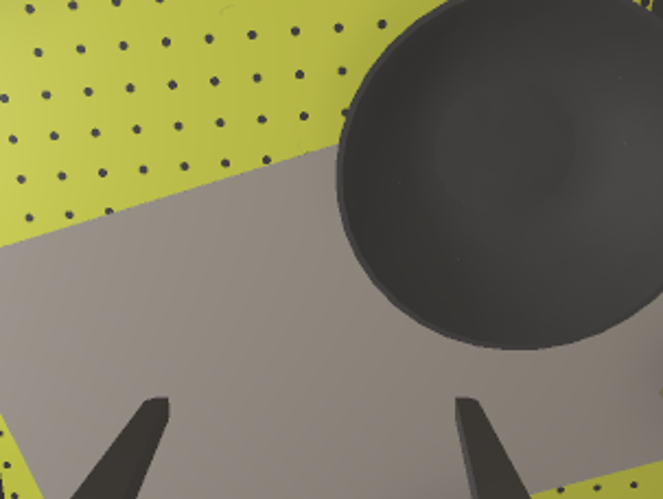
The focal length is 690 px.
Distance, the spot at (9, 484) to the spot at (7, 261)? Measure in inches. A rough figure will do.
6 inches

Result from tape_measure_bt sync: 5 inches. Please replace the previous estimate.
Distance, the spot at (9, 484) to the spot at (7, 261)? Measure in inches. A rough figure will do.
5 inches

